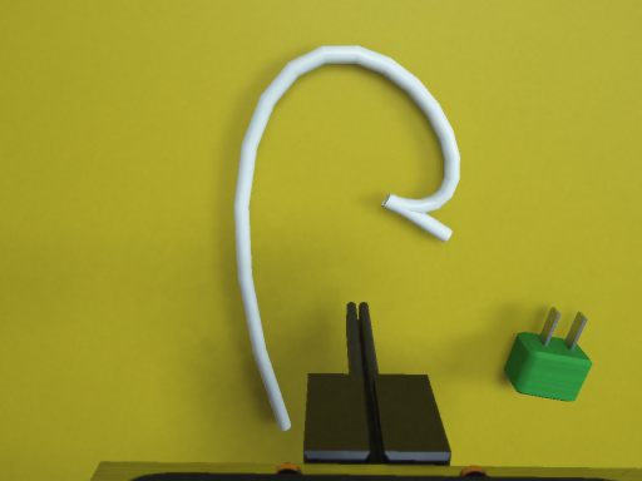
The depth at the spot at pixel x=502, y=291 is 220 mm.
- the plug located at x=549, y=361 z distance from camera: 210 mm
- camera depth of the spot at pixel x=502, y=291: 220 mm
